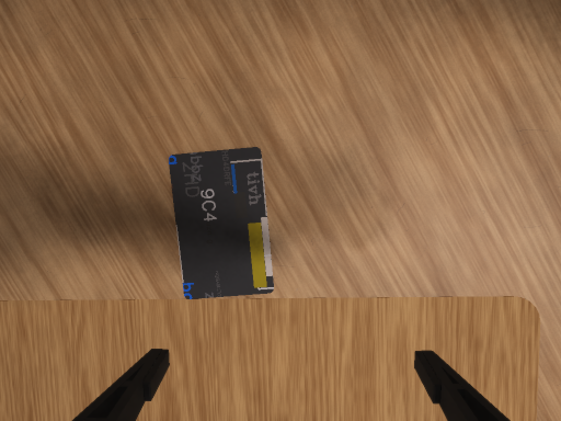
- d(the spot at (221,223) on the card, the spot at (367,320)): 0.103 metres
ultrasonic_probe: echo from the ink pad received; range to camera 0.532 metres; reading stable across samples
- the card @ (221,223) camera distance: 0.263 metres
